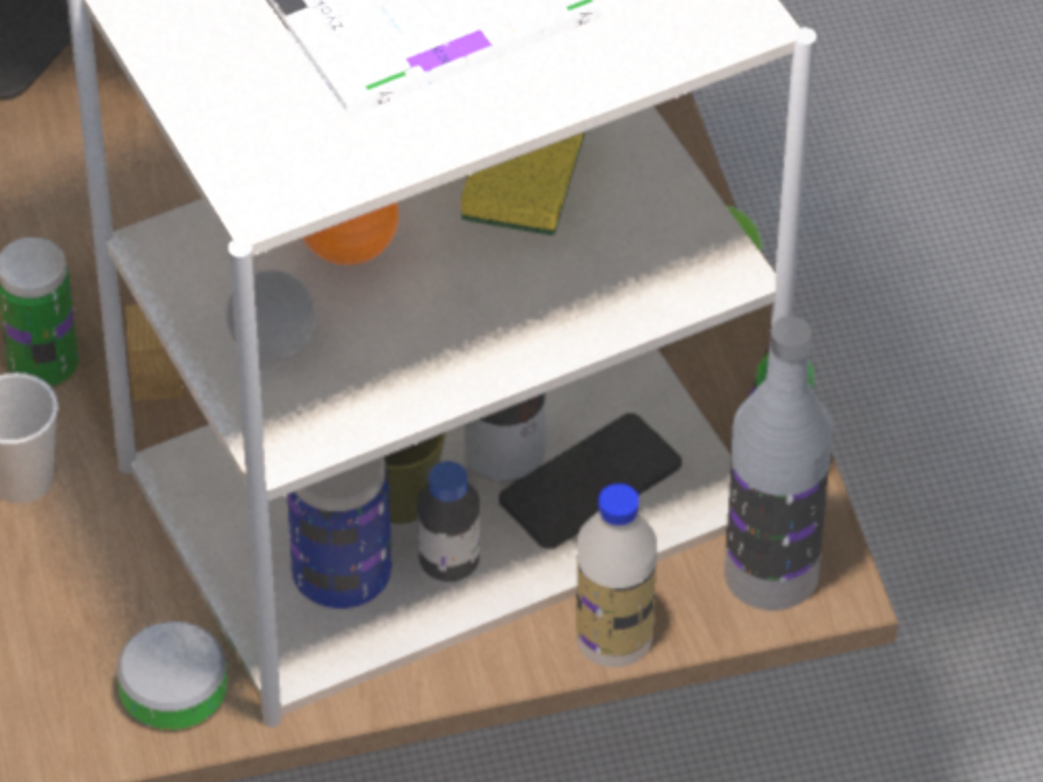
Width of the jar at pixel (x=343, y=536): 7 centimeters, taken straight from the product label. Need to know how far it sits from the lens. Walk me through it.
True size ≈ 7.0 cm (your figure)
Endpoints: (291, 537), (389, 531)
Apparent size = √((389 − 291)² + (537 − 531)²) = 98 px
Focal length ≈ 4270 px
Depth = focal length × true size ÷ apparent size = 4270 × 7.0 ÷ 98 = 305.0 cm
